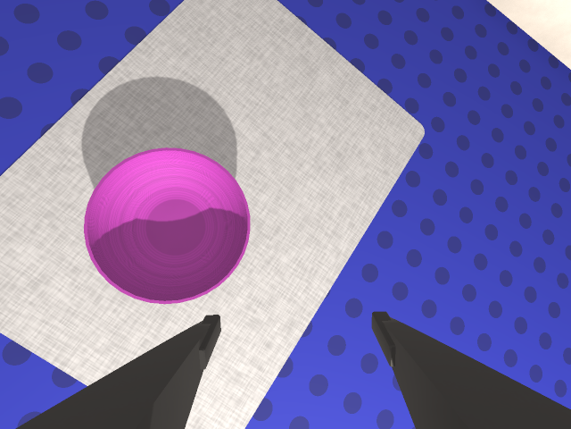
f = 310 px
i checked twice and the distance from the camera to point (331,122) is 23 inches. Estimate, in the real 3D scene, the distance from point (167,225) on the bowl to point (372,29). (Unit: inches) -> About 22.4 inches.
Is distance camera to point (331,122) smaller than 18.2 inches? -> No.
